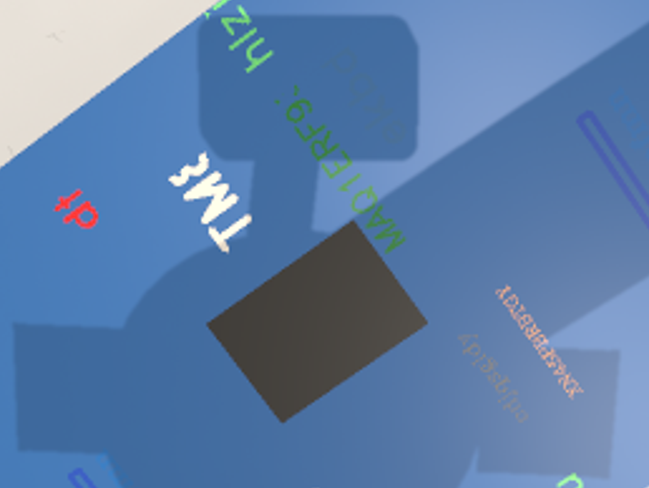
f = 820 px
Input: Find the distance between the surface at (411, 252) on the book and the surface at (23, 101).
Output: Approximately 0.118 metres.
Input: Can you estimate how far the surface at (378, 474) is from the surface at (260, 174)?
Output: Approximately 0.084 metres.
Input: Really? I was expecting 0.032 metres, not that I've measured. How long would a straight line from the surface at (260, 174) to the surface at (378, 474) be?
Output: Approximately 0.084 metres.
